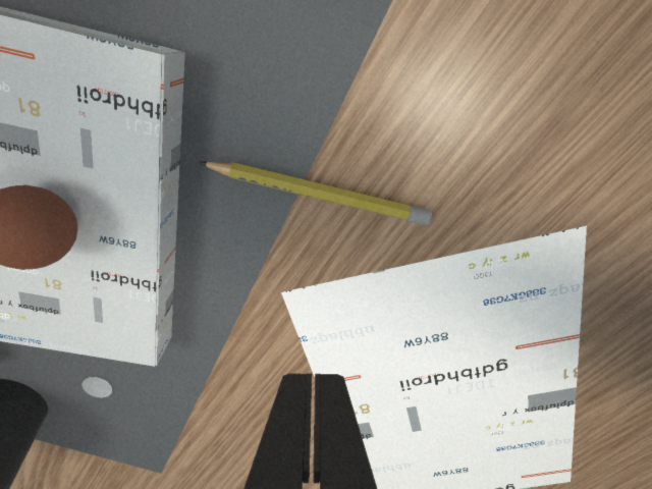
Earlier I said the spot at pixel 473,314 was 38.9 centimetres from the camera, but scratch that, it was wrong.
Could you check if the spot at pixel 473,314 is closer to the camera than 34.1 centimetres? yes
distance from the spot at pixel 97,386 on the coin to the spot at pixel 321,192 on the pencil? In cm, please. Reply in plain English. It's about 25.9 centimetres.
